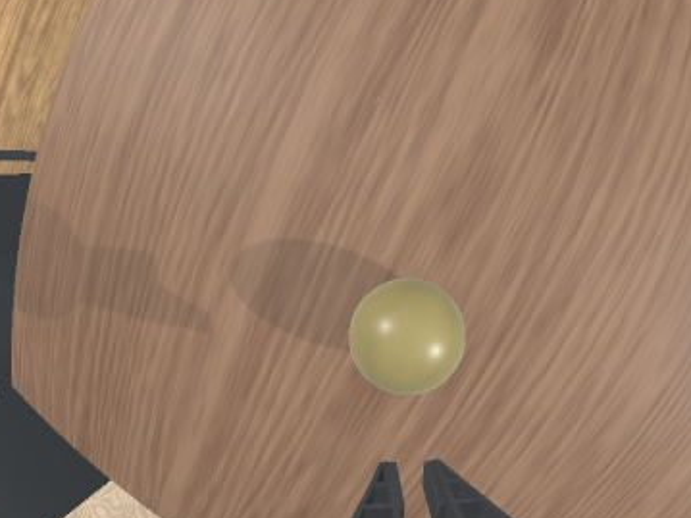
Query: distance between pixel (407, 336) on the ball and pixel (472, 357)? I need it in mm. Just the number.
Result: 52
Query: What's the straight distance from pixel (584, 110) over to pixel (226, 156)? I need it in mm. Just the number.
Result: 156
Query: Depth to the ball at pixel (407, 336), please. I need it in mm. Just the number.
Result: 127
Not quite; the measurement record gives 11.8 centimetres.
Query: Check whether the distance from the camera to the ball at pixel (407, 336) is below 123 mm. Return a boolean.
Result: true
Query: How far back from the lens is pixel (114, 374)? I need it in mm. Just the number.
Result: 203
